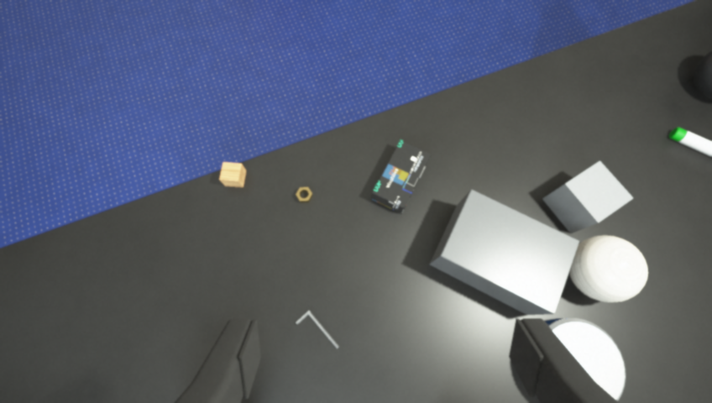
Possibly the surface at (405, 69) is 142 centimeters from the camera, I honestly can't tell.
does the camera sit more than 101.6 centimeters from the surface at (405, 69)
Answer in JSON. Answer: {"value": true}
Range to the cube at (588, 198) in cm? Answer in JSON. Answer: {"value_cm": 38.8}
